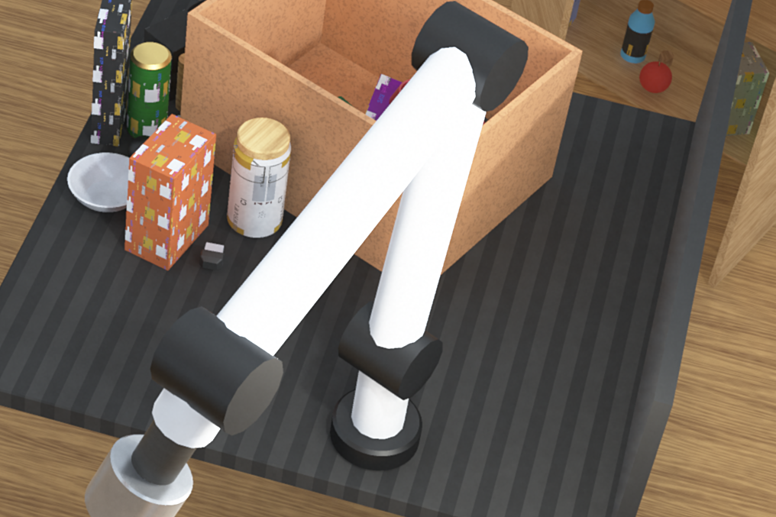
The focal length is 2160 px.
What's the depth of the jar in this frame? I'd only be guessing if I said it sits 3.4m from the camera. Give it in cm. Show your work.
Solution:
True size ≈ 15.9 cm
Endpoints: (253, 237), (265, 117)
Apparent size = √((265 - 253)² + (237 - 117)²) = 121 px
Depth = focal length × true size / apparent size = 2160 × 15.9 / 121 = 283.8 cm
